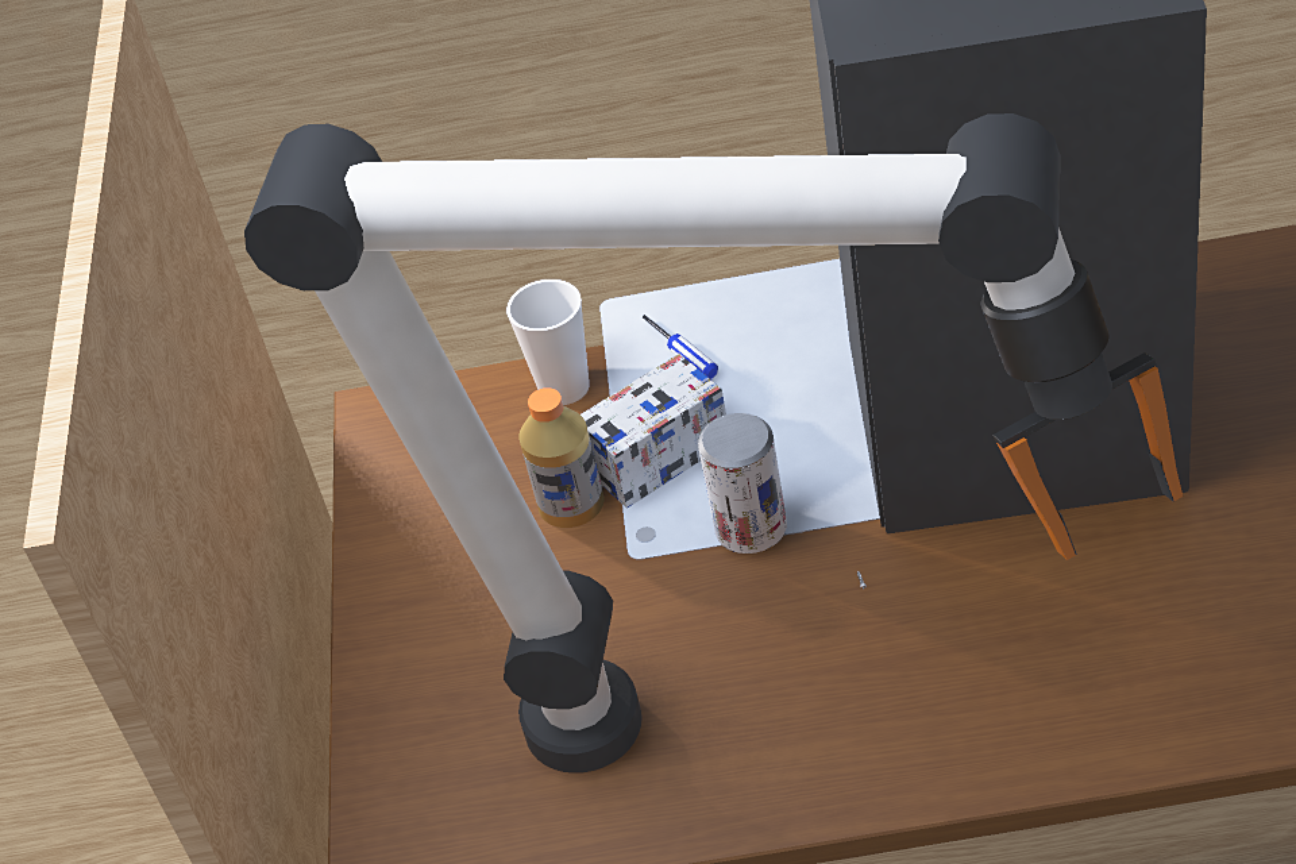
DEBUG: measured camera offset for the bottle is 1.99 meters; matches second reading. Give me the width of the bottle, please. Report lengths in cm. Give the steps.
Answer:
Depth ≈ 199.0 cm (from the question)
Edges: (527, 465), (591, 449)
Apparent size = sqrt((591 - 527)^2 + (465 - 449)^2) = 66 px
Focal length ≈ 2200 px
Physical size = depth * apparent size / focal length = 199.0 * 66 / 2200 = 6.0 cm
